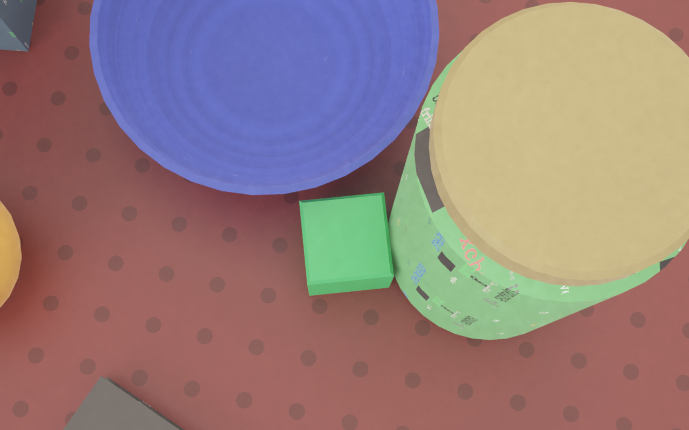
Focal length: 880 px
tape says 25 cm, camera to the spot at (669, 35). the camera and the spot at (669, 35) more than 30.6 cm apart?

no

